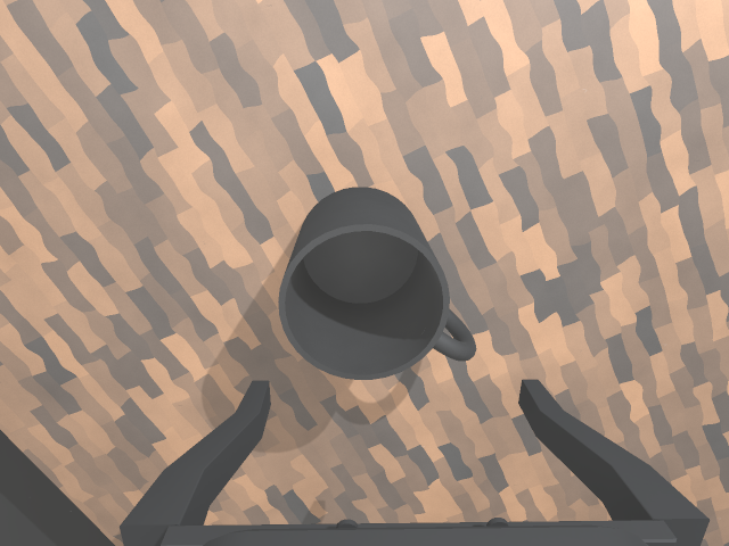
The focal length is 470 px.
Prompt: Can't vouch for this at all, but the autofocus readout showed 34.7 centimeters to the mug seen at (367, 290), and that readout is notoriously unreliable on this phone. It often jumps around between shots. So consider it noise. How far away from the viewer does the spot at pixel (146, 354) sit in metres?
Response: 0.316 m

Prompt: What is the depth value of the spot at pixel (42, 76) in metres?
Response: 0.253 m

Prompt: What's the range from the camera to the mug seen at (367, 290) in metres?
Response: 0.3 m

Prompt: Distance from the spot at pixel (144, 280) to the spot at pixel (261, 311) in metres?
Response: 0.076 m

